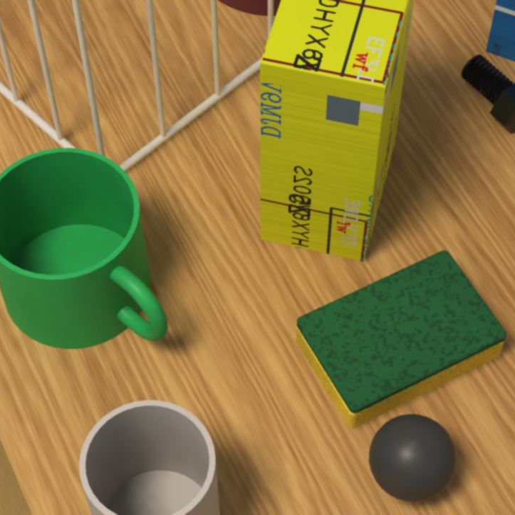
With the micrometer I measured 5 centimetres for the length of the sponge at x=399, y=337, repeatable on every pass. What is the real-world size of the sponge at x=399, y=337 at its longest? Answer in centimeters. 5 centimetres
